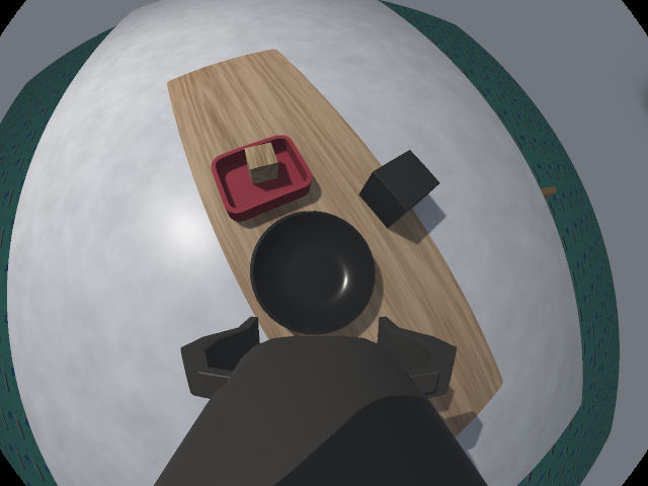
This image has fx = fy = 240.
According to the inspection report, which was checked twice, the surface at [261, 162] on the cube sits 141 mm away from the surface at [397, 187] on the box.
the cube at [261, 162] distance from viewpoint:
232 mm.
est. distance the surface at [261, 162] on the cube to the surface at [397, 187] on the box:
141 mm.
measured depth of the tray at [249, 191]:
252 mm.
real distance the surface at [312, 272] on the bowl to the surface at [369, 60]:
453 mm.
